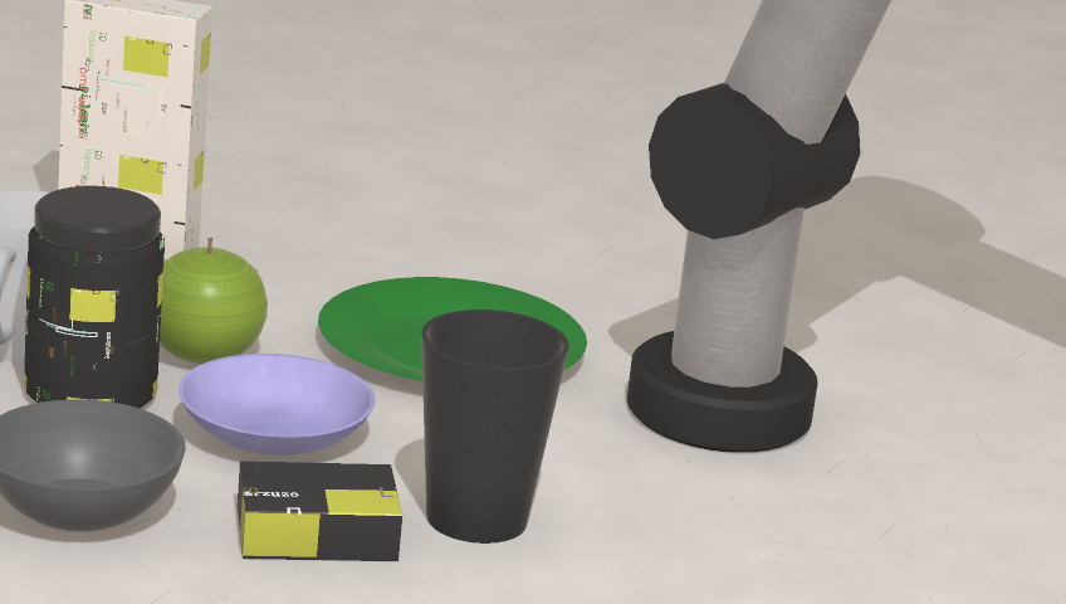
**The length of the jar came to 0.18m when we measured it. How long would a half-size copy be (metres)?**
0.09

